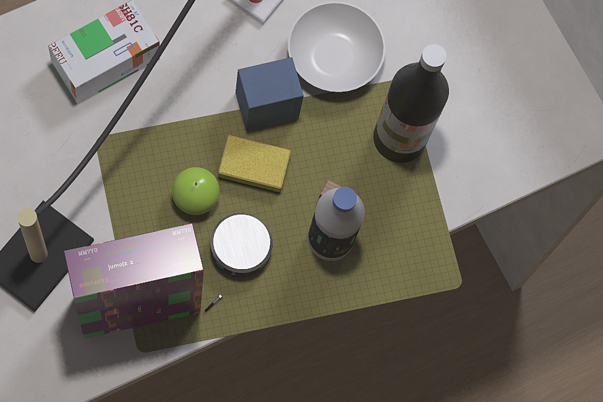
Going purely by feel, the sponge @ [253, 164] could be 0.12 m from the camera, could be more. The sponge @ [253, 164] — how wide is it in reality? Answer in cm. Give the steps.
Distance ≈ 212.9 cm
Endpoints: (222, 156), (285, 172)
Size in the image = √((285 − 222)² + (172 − 156)²) = 65 px
Focal length ≈ 1540 px
True size = distance × size in the image / focal length = 212.9 × 65 / 1540 = 9.0 cm
